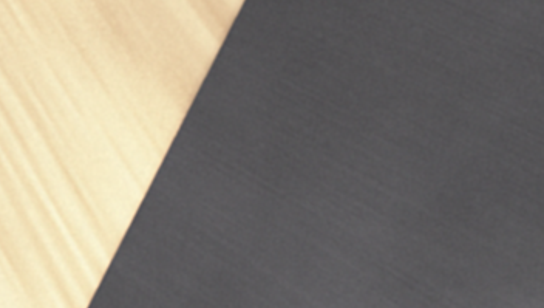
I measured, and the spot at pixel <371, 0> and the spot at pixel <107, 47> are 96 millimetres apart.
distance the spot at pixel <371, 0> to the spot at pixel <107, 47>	96 millimetres.
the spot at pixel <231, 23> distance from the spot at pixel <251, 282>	88 millimetres.
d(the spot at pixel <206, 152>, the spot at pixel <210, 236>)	28 millimetres.
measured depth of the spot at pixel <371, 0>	216 millimetres.
